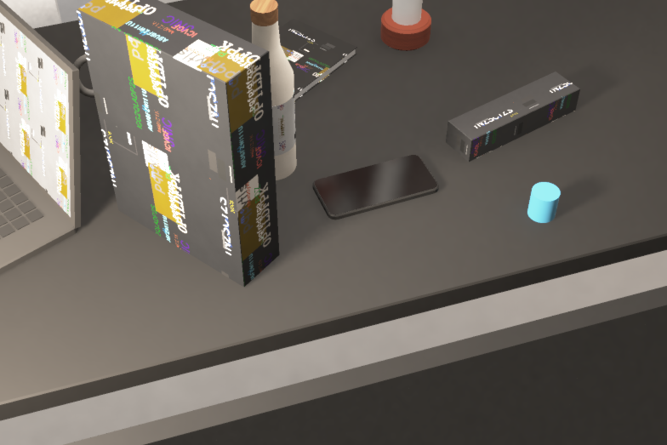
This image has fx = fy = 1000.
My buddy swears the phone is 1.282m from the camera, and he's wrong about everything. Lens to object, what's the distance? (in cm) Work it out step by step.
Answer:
True size ≈ 14.2 cm
Edge pixels: (319, 201), (430, 171)
Size in the image = √((430 - 319)² + (201 - 171)²) = 115 px
Depth = focal length × true size / size in the image = 1000 × 14.2 / 115 = 123.5 cm
